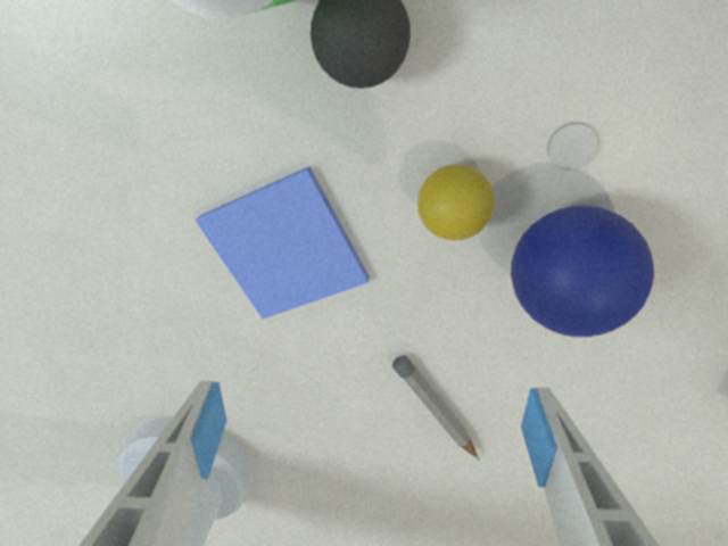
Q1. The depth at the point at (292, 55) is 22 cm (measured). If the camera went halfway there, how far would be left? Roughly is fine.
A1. 11 cm.

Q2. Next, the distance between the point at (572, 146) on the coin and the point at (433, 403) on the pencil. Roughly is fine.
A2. 16 cm.

